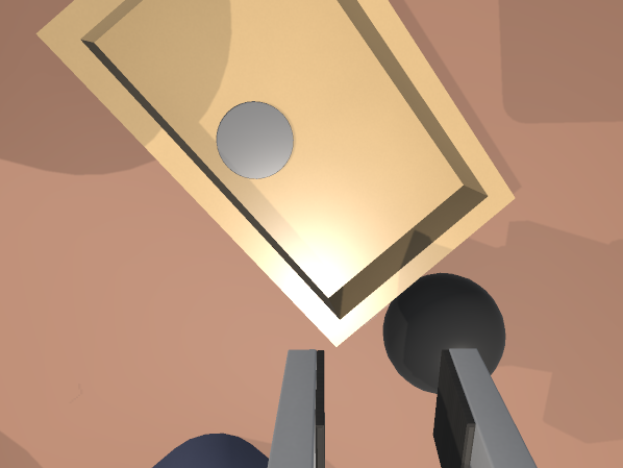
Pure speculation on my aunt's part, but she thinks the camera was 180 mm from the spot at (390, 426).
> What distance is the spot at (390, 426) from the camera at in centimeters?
Somewhere near 22cm.
